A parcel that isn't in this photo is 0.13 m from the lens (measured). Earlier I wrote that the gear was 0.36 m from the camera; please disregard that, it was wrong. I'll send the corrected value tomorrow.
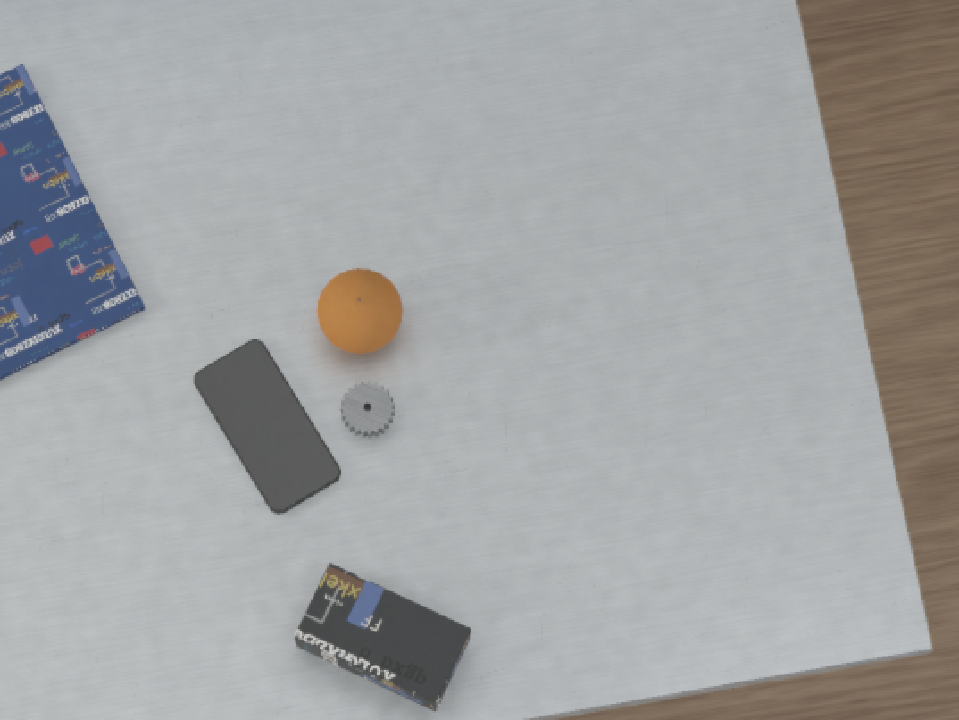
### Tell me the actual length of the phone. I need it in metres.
Approx. 0.14 m.

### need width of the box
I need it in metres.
Approx. 0.07 m.

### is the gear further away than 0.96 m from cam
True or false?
True.

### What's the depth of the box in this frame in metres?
Approx. 2.22 m.

